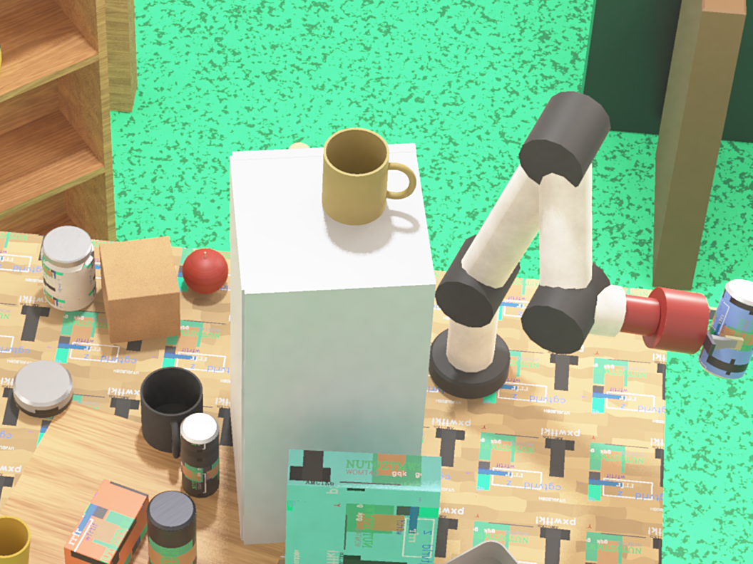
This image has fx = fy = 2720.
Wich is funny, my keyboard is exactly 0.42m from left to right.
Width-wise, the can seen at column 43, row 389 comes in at 0.08m.
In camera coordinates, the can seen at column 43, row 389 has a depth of 3.87m.
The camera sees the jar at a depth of 3.94m.
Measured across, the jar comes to 0.08m.
